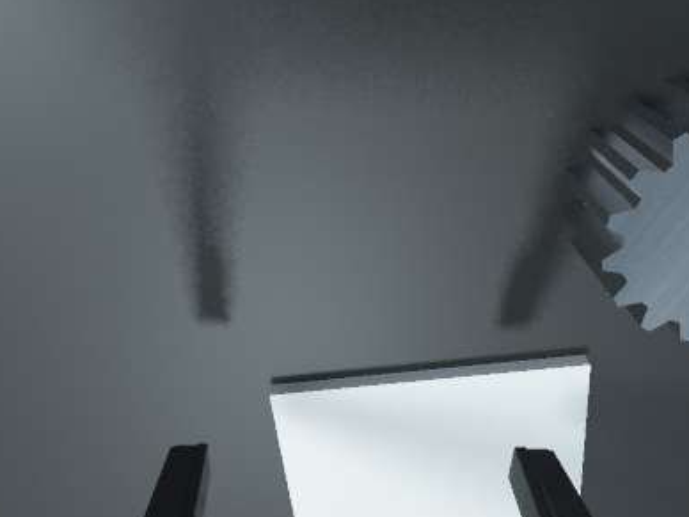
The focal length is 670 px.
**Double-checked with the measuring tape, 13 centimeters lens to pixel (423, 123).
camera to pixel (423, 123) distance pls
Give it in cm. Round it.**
13 centimeters

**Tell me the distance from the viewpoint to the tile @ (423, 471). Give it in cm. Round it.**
Approx. 17 centimeters

